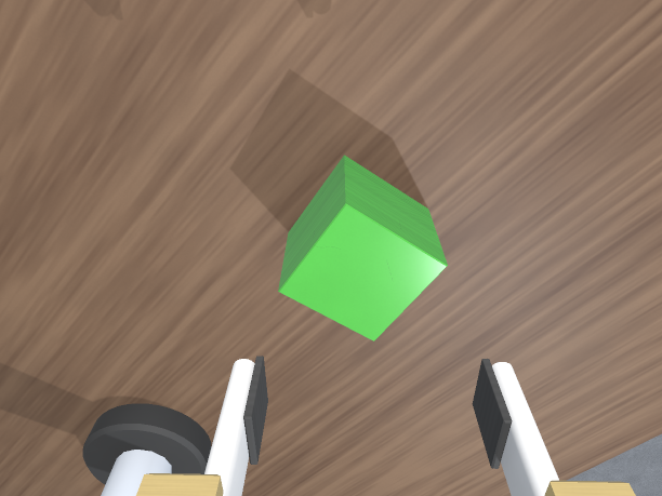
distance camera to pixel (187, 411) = 0.35 meters
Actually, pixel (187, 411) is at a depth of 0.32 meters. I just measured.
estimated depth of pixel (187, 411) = 0.32 meters
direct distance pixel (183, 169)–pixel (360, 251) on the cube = 0.1 meters
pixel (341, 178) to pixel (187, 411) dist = 0.21 meters
